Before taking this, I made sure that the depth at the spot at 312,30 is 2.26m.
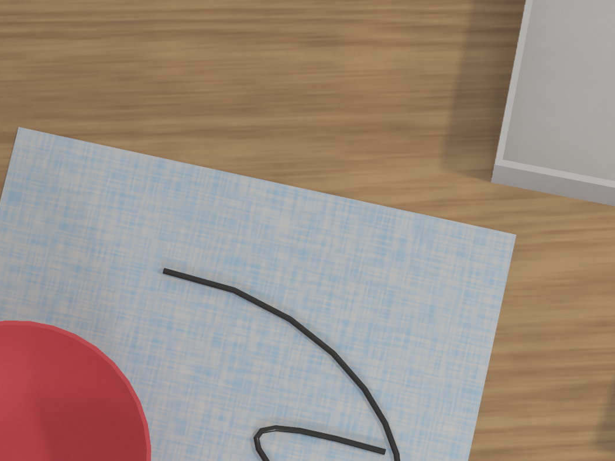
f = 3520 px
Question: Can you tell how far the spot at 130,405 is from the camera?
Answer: The depth is 2.15m.

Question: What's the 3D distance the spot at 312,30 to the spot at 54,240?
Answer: Straight line: 0.21m.

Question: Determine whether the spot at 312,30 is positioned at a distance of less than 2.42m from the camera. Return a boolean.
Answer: True

